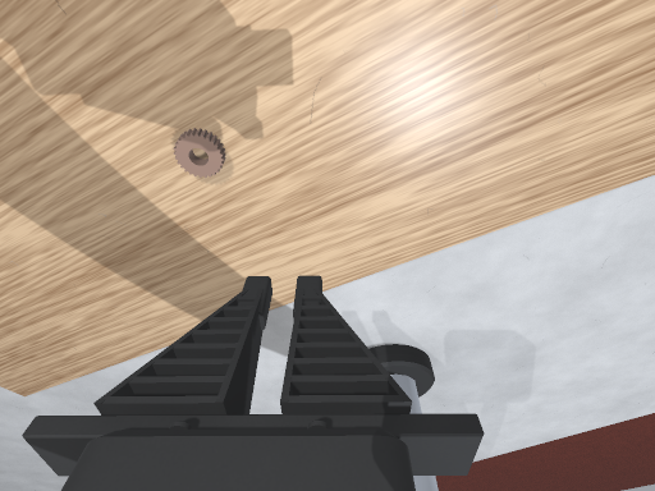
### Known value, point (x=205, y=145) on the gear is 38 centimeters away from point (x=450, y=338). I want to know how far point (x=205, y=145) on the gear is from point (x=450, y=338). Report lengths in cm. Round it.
38 centimeters

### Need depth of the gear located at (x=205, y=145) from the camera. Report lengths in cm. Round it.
27 centimeters

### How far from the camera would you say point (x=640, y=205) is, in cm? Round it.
33 centimeters

